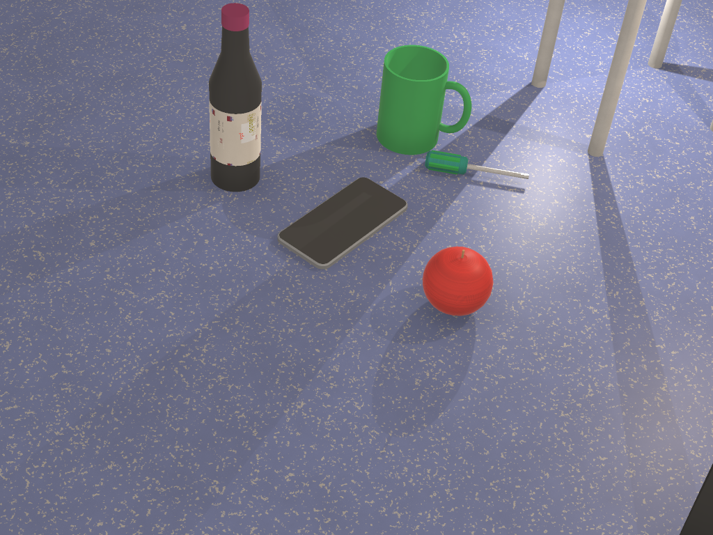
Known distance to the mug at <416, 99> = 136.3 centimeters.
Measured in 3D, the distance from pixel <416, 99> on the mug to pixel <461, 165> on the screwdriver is 9.9 centimeters.
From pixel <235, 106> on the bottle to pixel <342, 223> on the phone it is 18.2 centimeters.
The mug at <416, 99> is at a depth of 136.3 centimeters.
